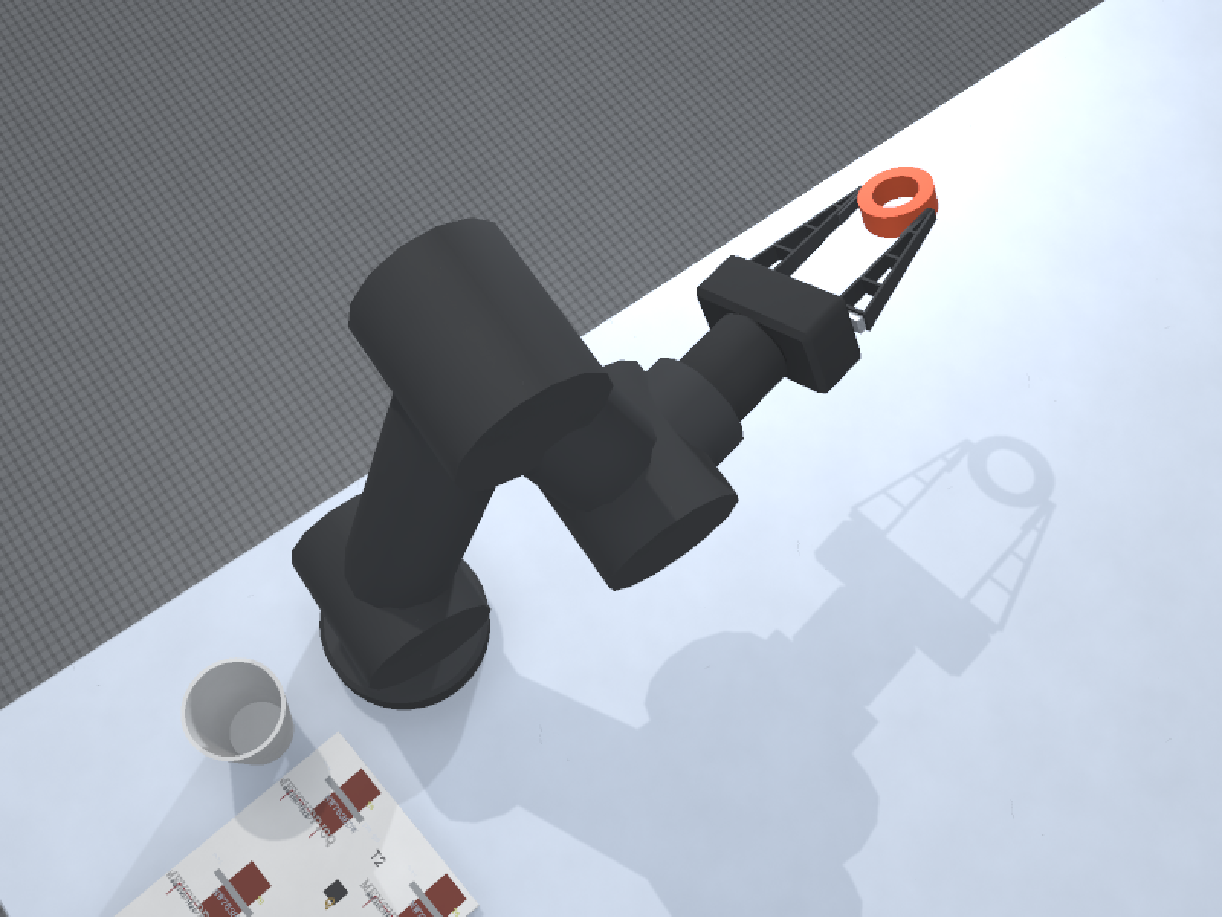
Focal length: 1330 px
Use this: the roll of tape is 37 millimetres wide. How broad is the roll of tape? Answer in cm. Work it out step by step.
True span ≈ 3.7 cm, as given
So the width is 3.7 cm.
